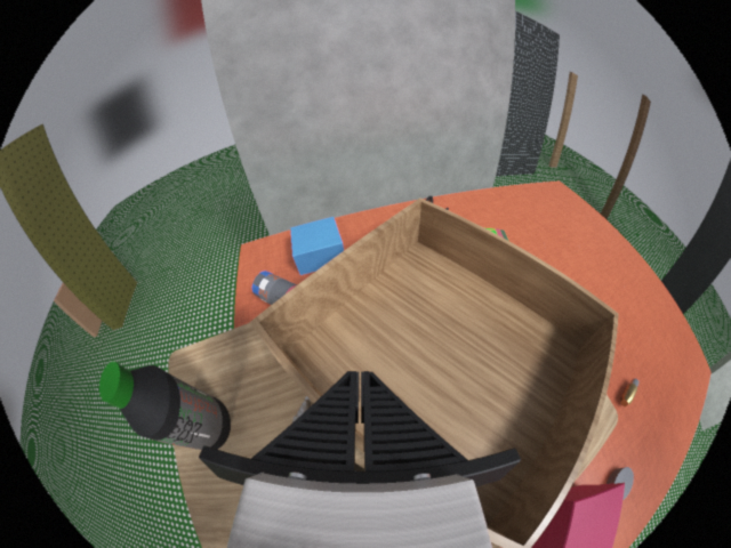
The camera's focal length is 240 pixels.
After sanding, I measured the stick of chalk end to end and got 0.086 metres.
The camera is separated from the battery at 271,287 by 0.24 metres.
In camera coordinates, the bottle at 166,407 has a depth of 0.105 metres.
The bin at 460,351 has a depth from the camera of 0.209 metres.
